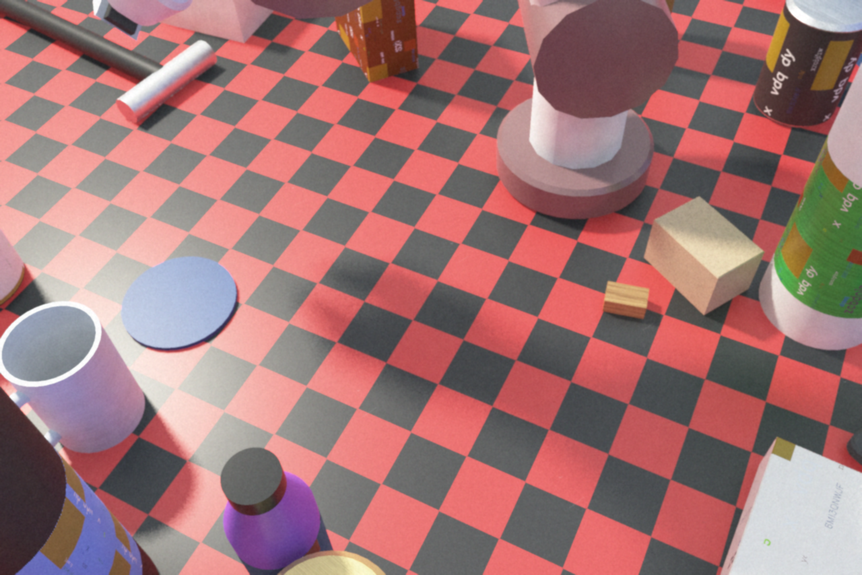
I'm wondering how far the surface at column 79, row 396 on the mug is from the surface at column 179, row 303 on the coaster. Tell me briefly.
0.14 meters or so.
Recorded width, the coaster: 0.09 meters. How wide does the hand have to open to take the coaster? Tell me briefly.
I'll go with the given 0.09 meters.
